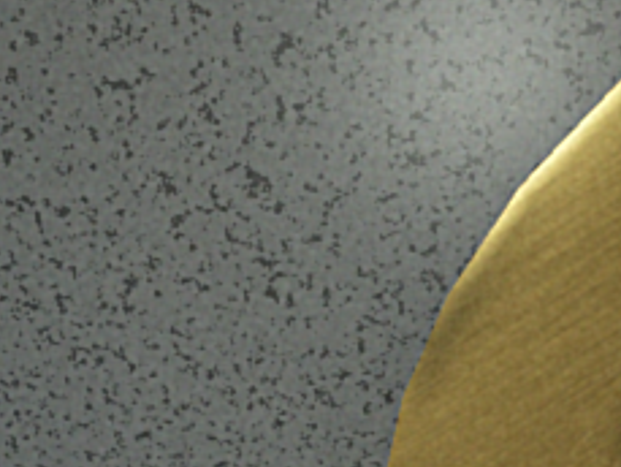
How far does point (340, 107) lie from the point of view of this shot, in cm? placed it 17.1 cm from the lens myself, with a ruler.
17.1
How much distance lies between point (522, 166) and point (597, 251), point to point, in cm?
2.7
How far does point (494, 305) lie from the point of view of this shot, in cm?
16.1
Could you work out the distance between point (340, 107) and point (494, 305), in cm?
5.6
